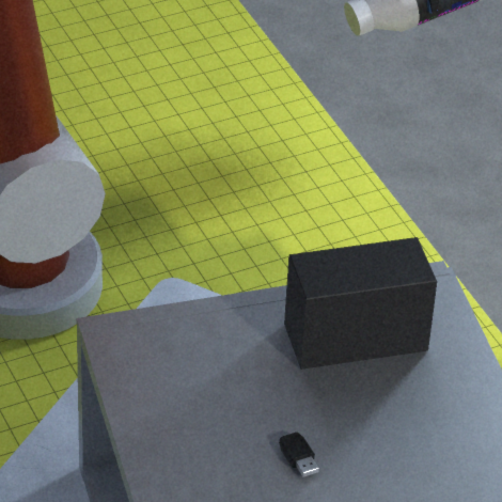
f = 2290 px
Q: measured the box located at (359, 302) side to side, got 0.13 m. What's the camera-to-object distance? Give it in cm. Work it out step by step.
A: Physical size = 13.0 cm (given)
Opposite edges: (286, 313), (435, 292)
Size in the image = √((435 - 286)² + (313 - 292)²) = 150 px
Depth = focal length · physical size / size in the image = 2290 · 13.0 / 150 = 198.5 cm
